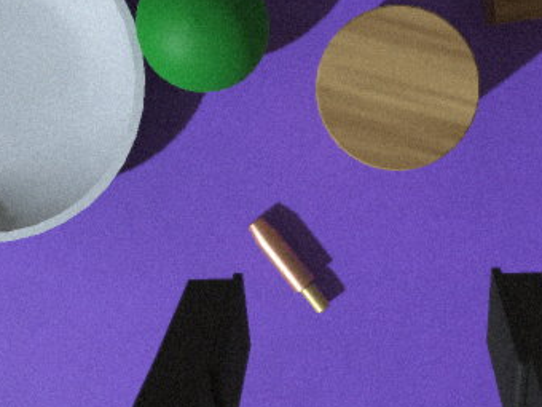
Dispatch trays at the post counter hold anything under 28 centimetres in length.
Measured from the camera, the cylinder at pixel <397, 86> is 20 centimetres away.
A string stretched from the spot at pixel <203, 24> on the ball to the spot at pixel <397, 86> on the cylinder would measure 6 centimetres.
